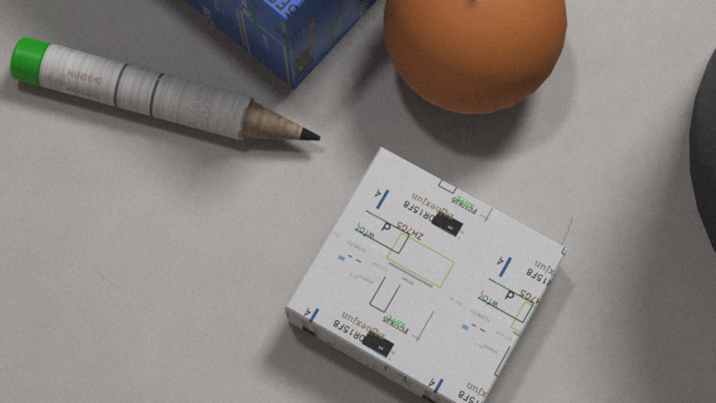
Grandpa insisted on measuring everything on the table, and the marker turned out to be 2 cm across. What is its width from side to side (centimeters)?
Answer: 2 cm
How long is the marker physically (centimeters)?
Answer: ~15 cm
